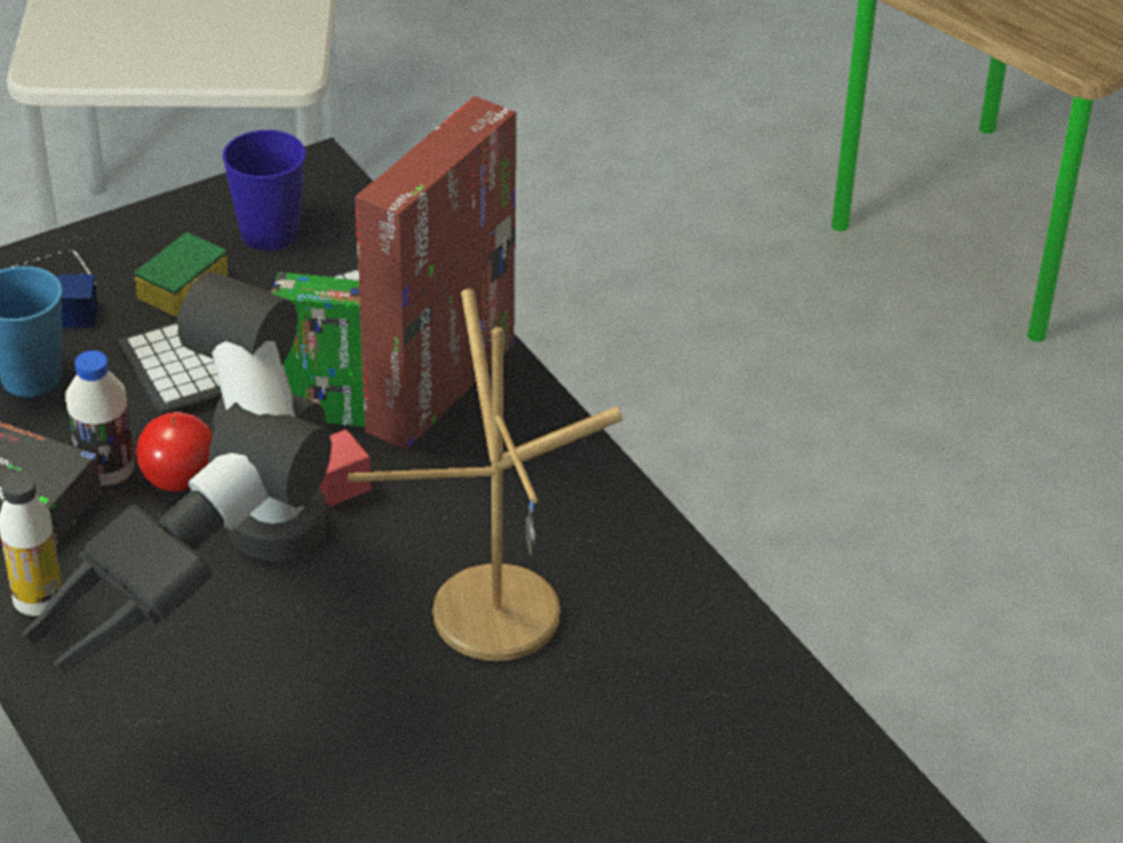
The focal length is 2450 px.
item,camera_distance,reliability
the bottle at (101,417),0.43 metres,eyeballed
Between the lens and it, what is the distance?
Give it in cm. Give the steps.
Physical size ≈ 5.4 cm
Opposite edges: (71, 422), (127, 414)
Size in pixels = sqrt((127 - 71)^2 + (422 - 414)^2) = 57 px
Distance from the camera = focal length * physical size / size in pixels = 2450 * 5.4 / 57 = 232.1 cm
